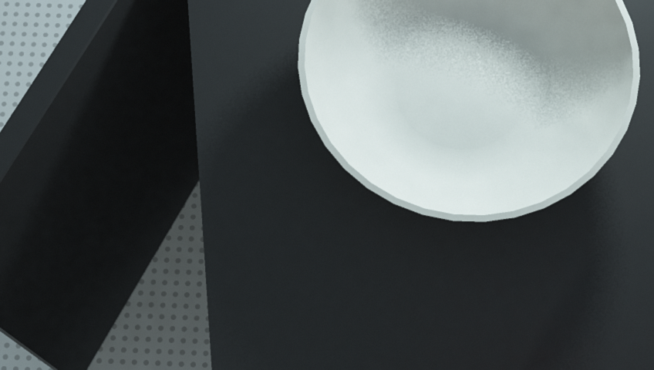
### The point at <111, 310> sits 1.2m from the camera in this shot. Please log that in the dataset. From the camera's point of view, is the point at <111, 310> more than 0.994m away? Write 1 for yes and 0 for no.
1

